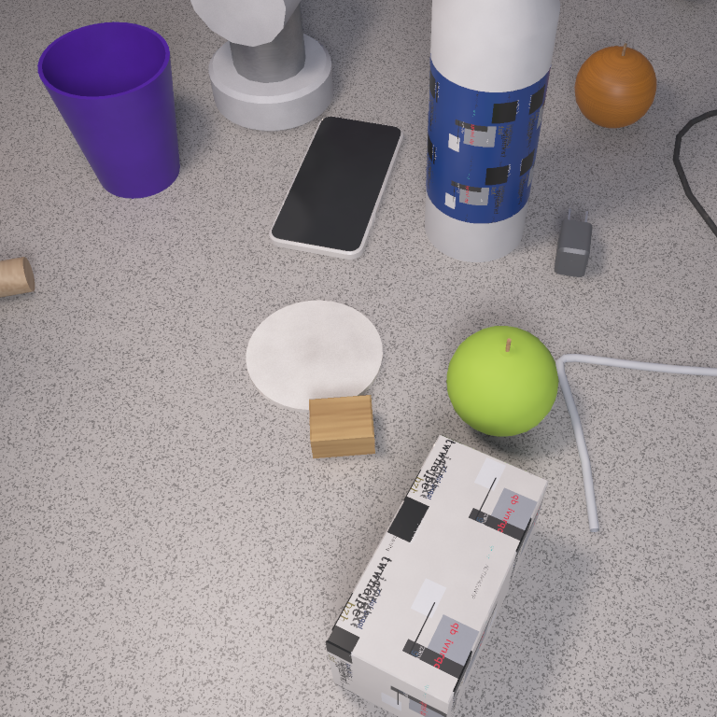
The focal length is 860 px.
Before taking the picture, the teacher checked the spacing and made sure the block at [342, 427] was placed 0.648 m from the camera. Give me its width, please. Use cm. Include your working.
Depth ≈ 64.8 cm (as stated)
Edges: (310, 429), (372, 424)
Size in the image = √((372 - 310)² + (429 - 424)²) = 62 px
Real size = depth × size in the image / focal length = 64.8 × 62 / 860 = 4.7 cm
